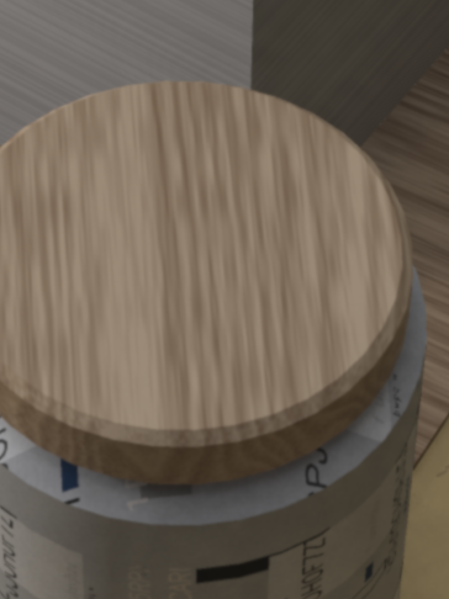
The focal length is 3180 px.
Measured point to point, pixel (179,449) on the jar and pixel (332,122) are 8 in apart.
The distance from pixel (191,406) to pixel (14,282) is 1.6 in.
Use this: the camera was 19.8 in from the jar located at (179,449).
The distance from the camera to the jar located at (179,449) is 19.8 in.
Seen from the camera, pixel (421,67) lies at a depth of 28.3 in.
